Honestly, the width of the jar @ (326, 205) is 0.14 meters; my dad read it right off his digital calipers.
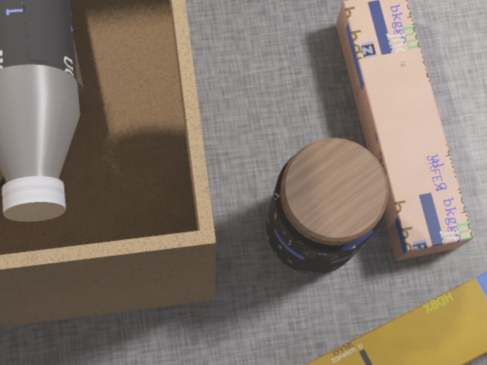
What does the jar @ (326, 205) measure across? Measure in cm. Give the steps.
Real size ≈ 14.0 cm (from the question)
There's nothing to calculate: the width is 14.0 cm.
